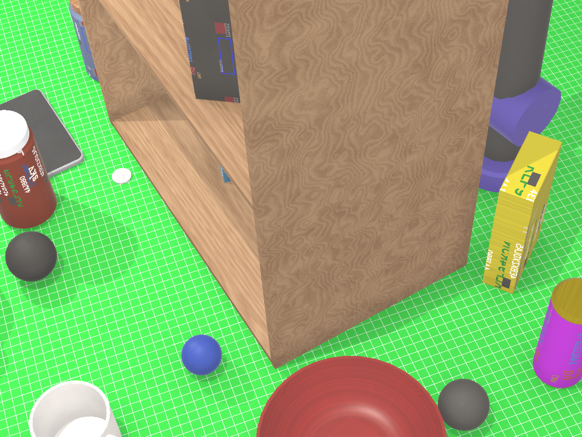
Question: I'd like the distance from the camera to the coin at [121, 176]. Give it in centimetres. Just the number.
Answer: 126.6

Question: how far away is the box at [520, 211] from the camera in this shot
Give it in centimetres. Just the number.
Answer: 102.7

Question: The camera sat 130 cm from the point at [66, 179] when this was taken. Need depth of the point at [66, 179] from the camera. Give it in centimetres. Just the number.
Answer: 130

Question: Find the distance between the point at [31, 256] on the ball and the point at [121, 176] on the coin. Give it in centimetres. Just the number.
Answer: 18.2

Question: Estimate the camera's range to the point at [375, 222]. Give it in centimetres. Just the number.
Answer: 101.9

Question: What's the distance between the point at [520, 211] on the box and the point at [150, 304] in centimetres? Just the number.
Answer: 43.1

